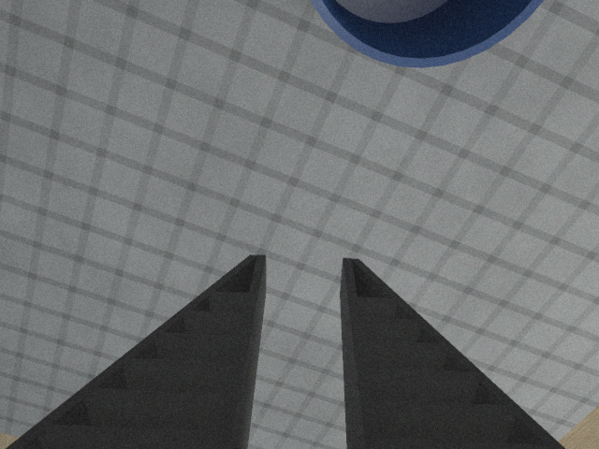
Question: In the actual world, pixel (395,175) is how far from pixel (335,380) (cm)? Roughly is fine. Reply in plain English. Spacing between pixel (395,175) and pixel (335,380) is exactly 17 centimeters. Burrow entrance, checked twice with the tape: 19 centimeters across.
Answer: The direct distance between pixel (395,175) and pixel (335,380) works out to 17 centimeters.

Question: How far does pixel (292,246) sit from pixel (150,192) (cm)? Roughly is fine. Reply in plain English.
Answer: Straight-line distance, pixel (150,192) to pixel (292,246): 9 centimeters.

